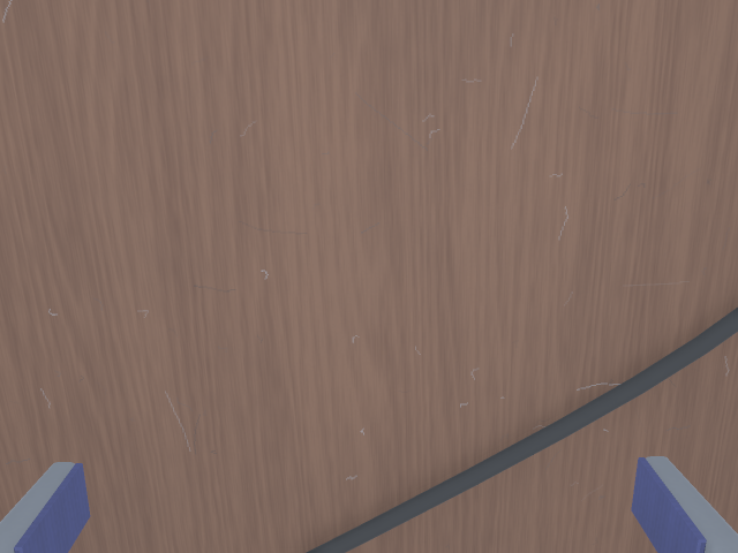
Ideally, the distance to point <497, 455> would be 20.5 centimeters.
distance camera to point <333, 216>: 17 centimeters
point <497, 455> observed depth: 19.1 centimeters
